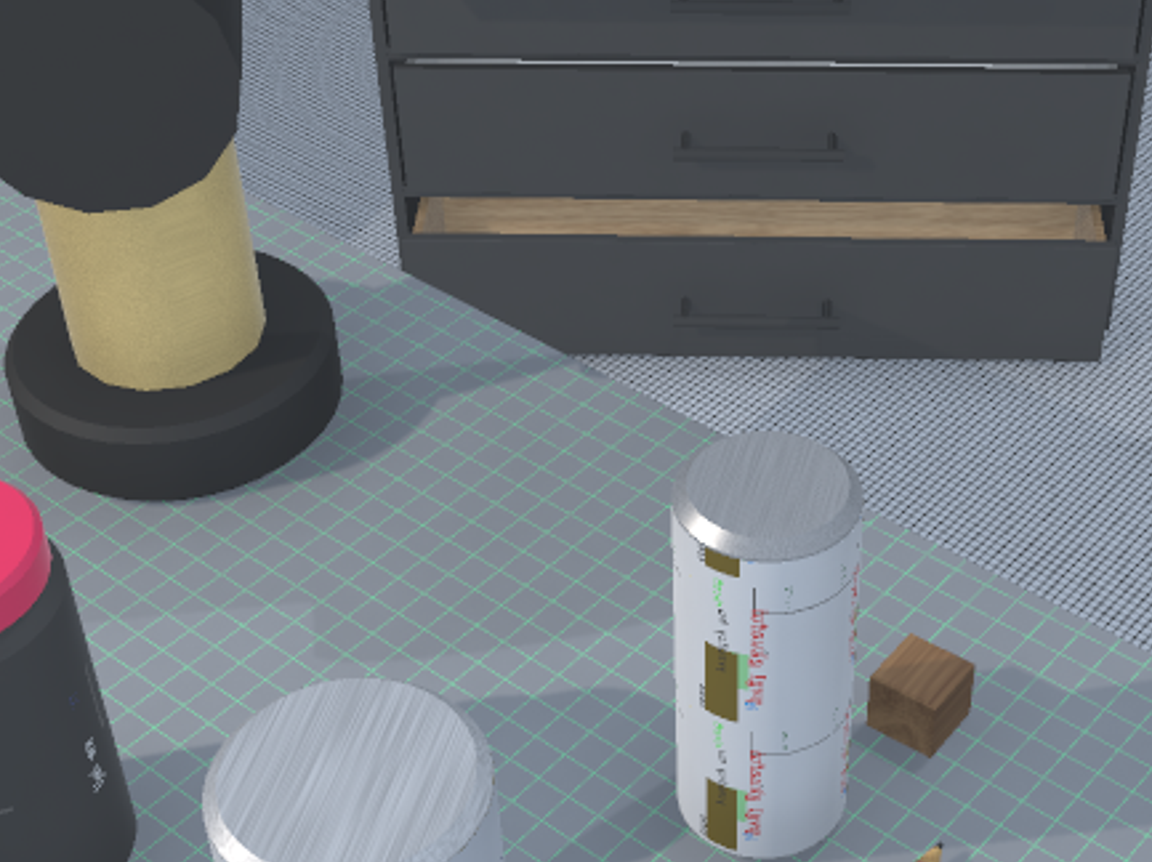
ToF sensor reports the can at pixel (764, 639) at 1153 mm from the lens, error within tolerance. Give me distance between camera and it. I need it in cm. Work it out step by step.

Distance from the camera ≈ 115.3 cm (given)
So the depth is 115.3 cm.
